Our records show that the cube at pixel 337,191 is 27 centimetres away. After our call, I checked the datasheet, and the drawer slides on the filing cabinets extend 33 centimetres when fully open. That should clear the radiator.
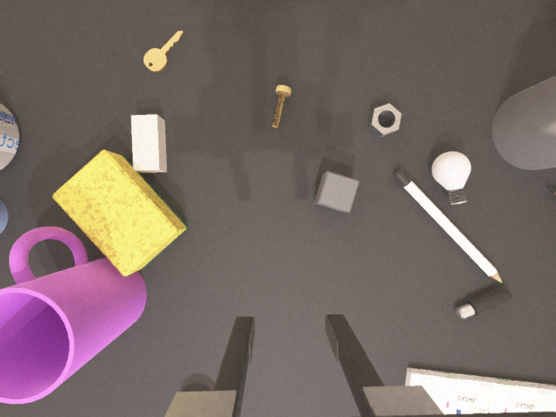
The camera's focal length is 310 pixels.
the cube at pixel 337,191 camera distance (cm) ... 27
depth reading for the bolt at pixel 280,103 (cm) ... 28.9
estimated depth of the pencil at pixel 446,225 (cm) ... 29.2
